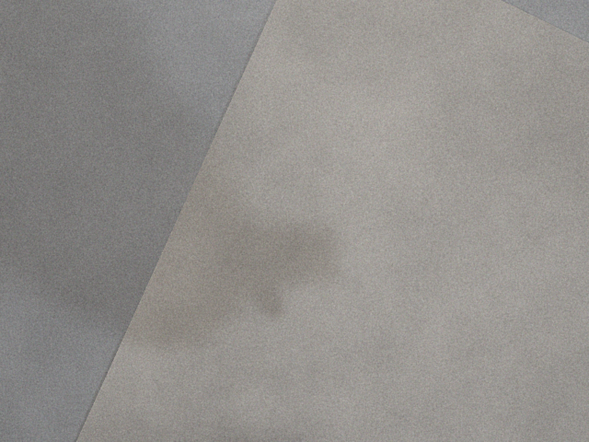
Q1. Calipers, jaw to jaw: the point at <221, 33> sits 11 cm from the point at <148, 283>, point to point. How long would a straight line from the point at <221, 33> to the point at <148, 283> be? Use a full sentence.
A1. The vector from the point at <221, 33> to the point at <148, 283> has a length of 11 cm.

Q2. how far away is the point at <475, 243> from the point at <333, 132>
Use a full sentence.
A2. The segment joining the point at <333, 132> and the point at <475, 243> has a length of 7.5 cm.

